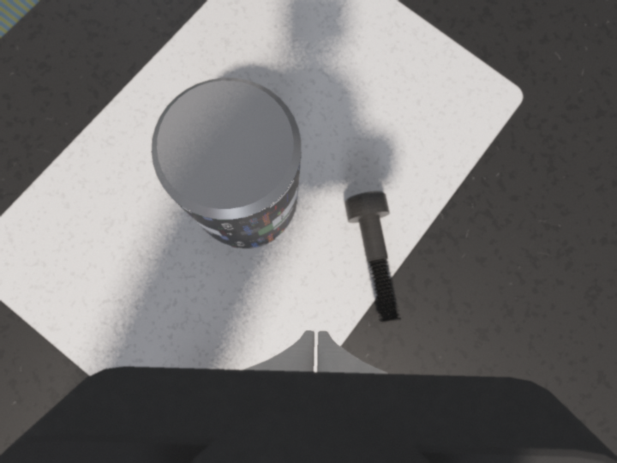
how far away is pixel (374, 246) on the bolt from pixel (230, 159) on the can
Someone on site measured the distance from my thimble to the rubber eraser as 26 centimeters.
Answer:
12.6 centimeters
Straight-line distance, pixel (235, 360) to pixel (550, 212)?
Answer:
25.7 centimeters
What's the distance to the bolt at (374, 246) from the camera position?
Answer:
29.7 centimeters
